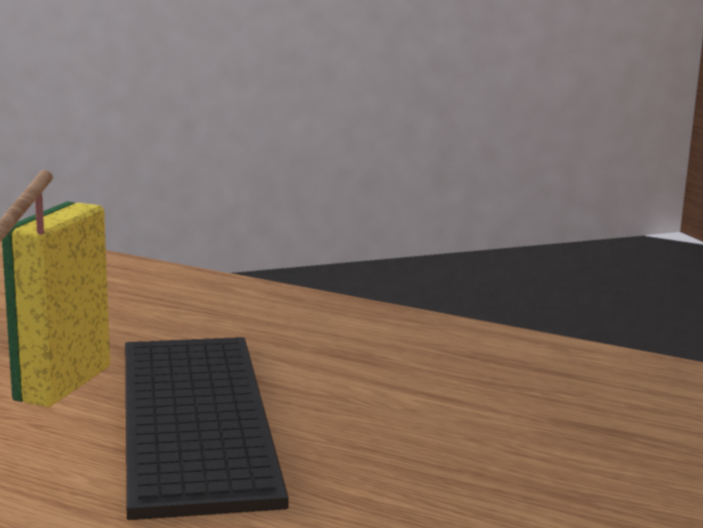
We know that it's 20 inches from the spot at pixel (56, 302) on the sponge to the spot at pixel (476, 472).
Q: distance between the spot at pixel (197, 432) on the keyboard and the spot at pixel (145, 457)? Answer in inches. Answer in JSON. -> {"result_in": 2.5}
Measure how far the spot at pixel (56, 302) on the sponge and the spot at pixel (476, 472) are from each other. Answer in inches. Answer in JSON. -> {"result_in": 20}
